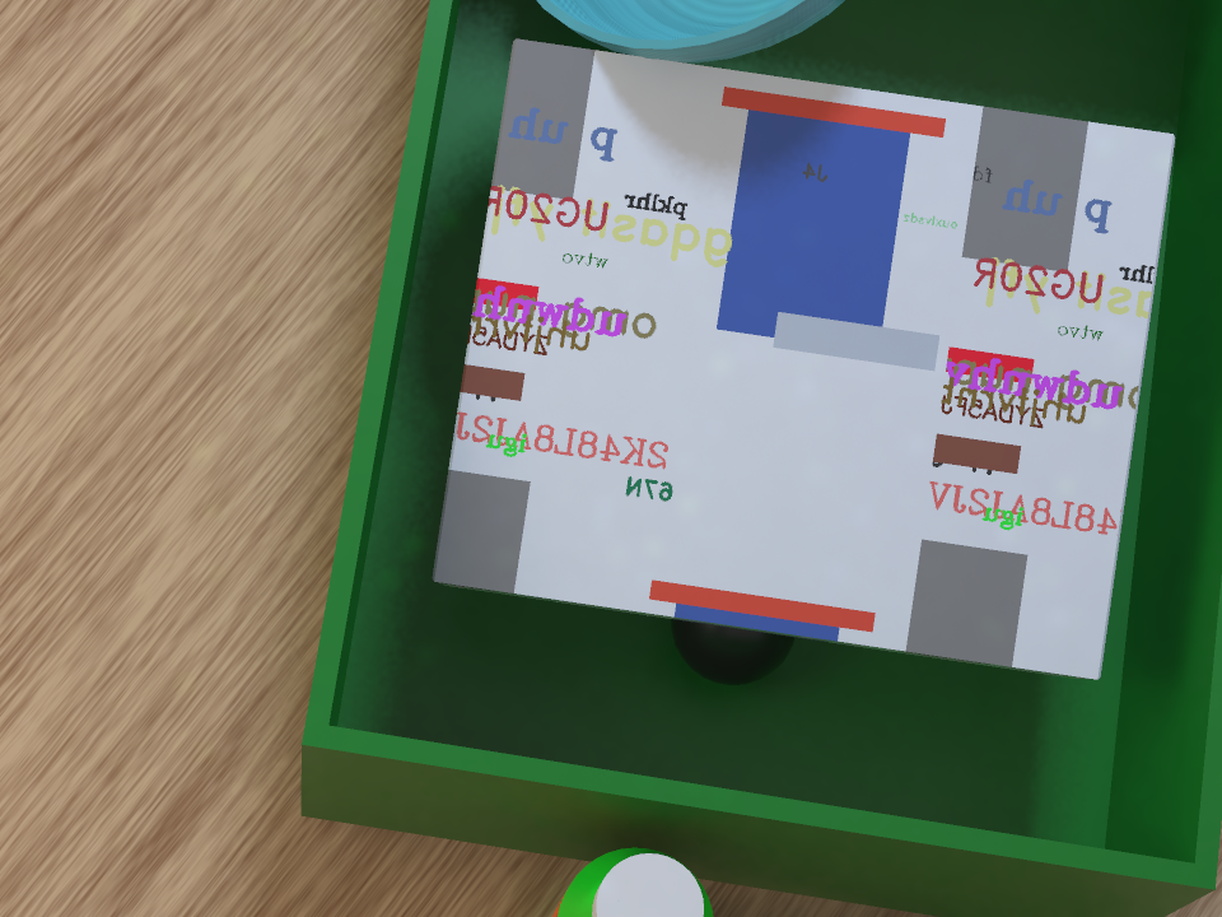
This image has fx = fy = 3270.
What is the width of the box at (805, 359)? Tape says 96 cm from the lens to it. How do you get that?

Depth ≈ 96.0 cm (from the question)
Edges: (472, 311), (1137, 408)
Apparent span = √((1137 - 472)² + (408 - 311)²) = 672 px
Physical span = depth × apparent span / focal length = 96.0 × 672 / 3270 = 19.7 cm
